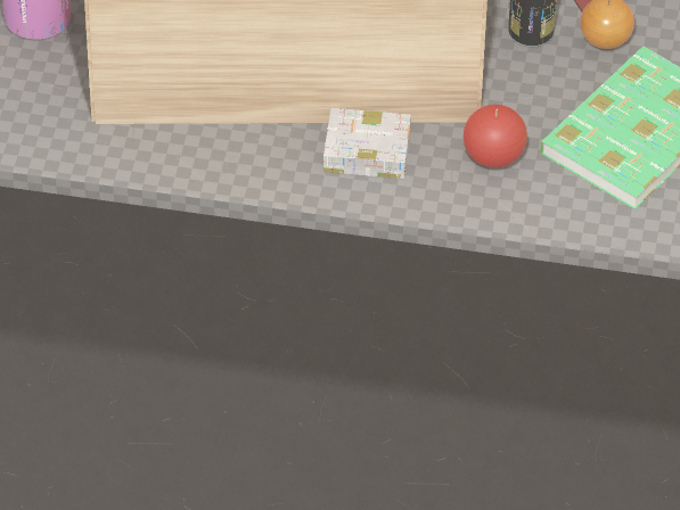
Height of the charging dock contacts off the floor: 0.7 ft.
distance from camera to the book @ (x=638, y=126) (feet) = 13.7
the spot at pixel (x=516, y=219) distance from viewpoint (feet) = 13.5
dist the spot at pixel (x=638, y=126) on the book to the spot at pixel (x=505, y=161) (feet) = 0.5
